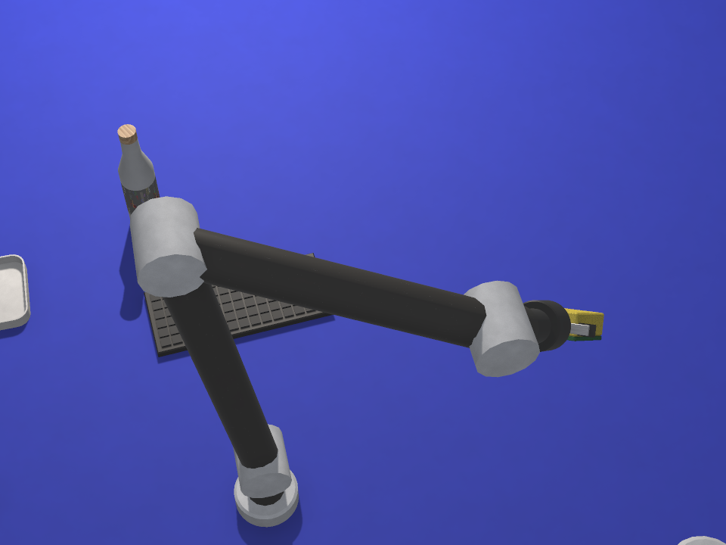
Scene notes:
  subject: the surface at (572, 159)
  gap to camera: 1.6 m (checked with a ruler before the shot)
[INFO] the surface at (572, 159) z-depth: 1.6 m
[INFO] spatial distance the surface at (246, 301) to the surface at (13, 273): 0.31 m
